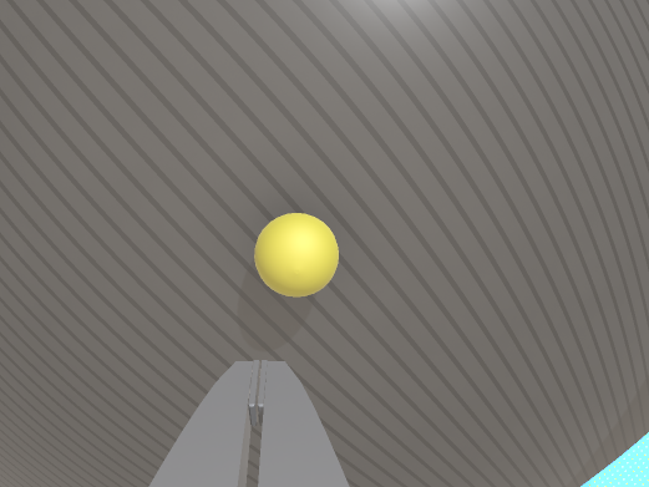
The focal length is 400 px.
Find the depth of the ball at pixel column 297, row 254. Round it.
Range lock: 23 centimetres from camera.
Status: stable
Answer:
23 centimetres.
